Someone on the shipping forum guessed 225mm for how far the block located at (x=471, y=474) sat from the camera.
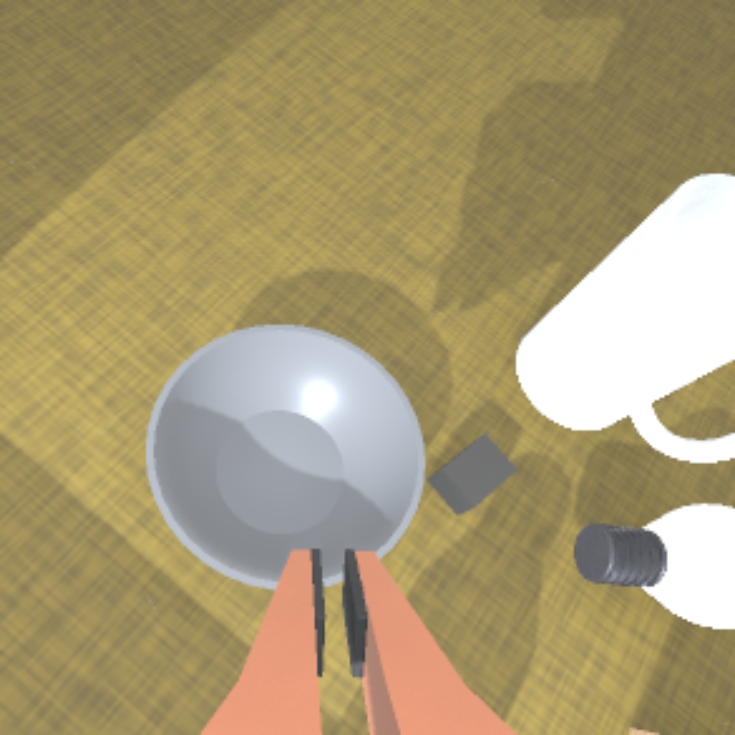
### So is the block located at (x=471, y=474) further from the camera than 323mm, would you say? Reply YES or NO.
NO

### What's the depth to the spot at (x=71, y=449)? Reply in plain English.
Approximately 215mm.

